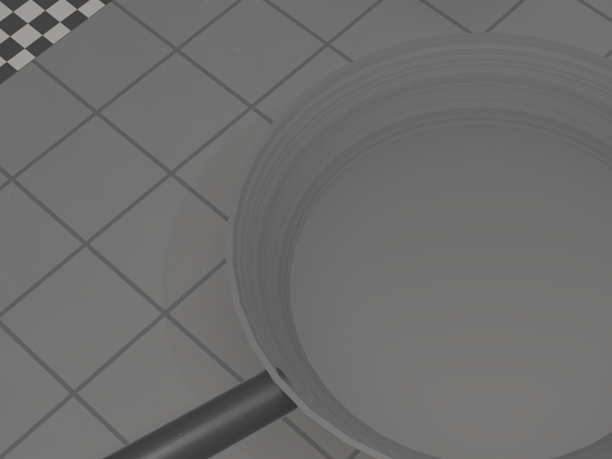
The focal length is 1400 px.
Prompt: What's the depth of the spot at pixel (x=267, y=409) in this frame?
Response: 23.2 in

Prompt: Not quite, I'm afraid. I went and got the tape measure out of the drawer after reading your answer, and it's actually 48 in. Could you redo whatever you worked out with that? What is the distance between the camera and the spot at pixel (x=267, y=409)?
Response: 48 in

